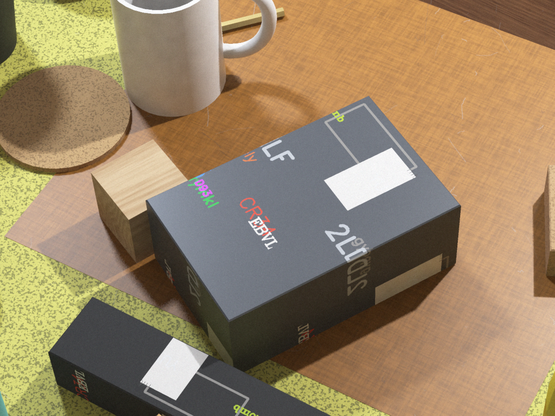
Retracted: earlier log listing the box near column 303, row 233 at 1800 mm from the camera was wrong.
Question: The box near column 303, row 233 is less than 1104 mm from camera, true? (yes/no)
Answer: yes

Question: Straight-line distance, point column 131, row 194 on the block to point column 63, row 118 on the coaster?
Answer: 120 mm

